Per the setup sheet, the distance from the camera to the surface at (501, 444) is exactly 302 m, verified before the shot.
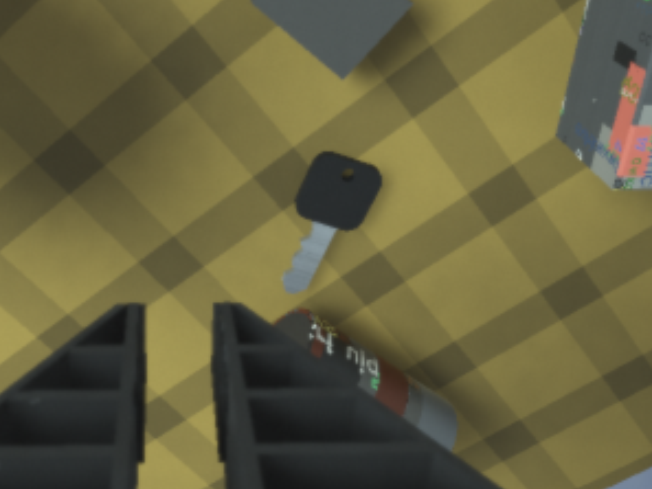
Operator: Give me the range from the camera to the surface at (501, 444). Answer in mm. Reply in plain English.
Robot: It looks closer to 302 mm, so I'd double-check that 302 m.
